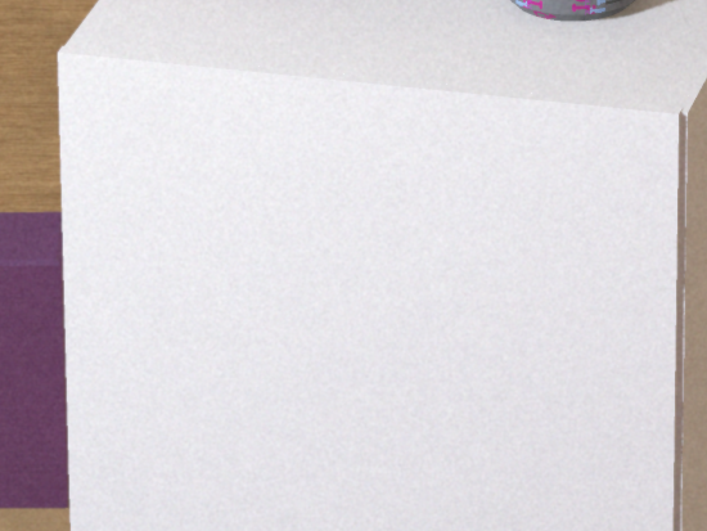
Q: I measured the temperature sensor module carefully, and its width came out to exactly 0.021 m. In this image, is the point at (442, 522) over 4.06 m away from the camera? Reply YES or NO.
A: NO.
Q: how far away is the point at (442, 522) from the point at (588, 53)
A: 0.24 m.
